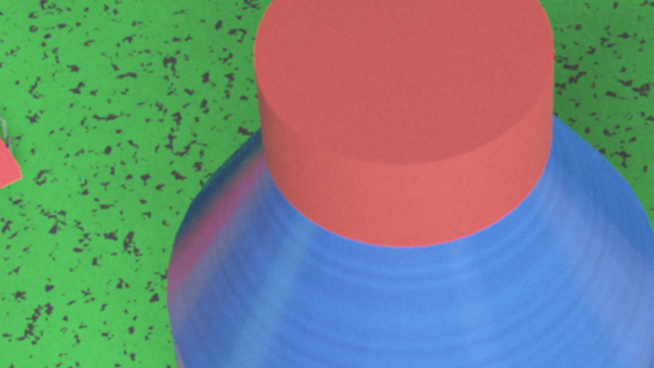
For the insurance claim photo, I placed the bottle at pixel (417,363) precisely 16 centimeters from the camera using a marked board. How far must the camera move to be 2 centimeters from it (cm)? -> It works out to 14 centimeters.
